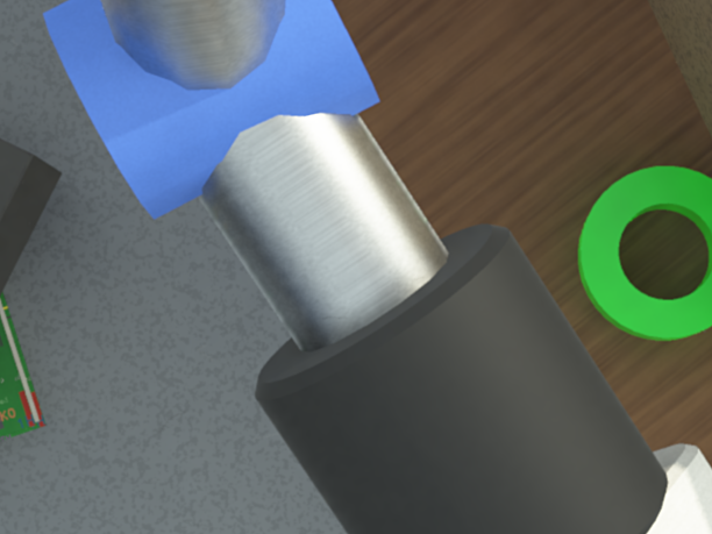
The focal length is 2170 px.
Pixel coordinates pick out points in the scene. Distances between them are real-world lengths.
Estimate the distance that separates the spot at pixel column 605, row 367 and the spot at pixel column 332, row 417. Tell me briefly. ~9.7 inches
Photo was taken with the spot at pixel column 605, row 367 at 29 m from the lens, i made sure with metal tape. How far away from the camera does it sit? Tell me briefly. That 29 m doesn't fit this picture. I'd estimate 28.6 inches.
